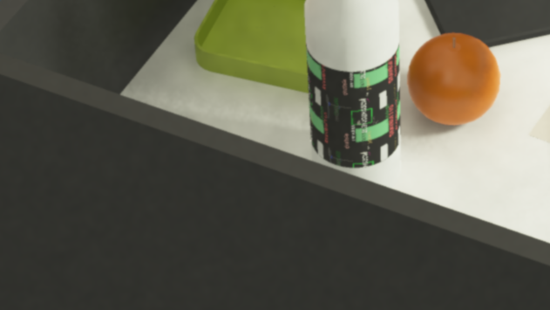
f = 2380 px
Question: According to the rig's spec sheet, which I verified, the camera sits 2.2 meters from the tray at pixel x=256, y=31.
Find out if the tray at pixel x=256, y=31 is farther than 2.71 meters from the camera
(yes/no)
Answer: no

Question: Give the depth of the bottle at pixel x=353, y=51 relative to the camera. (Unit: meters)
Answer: 1.92 meters

